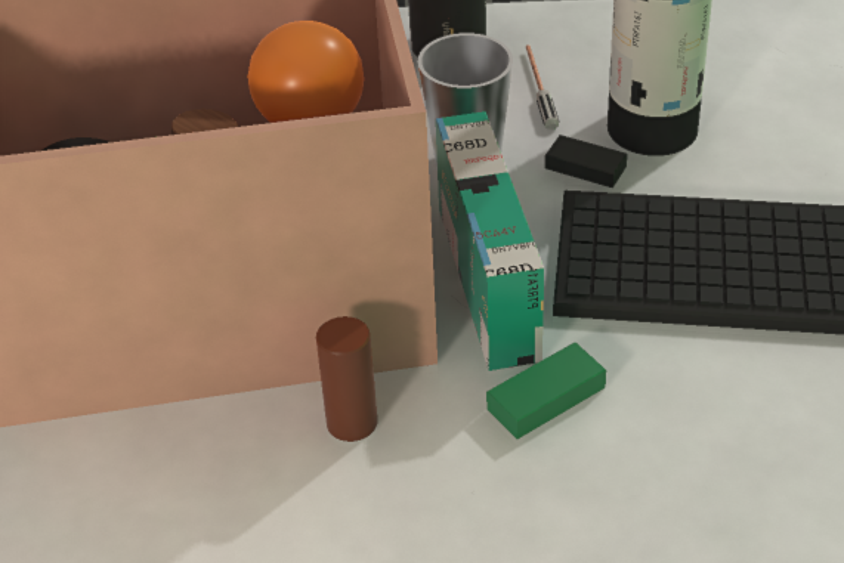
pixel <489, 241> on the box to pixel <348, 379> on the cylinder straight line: 5.3 inches
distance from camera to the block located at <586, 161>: 46 inches
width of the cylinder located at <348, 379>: 1.3 inches
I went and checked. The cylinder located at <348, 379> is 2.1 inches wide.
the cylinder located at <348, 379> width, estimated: 2.1 inches
